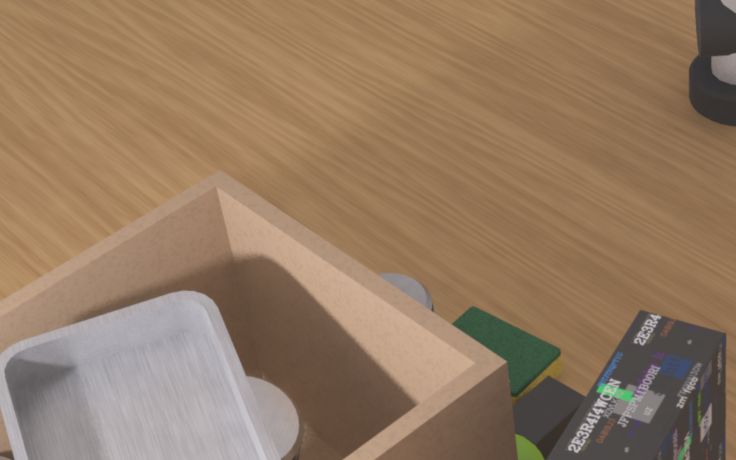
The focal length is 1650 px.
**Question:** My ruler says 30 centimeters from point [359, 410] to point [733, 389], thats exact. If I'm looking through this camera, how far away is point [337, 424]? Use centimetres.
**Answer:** 125 centimeters

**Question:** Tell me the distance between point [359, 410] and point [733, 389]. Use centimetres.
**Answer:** 30 centimeters

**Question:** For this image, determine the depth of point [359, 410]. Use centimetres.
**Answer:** 120 centimeters

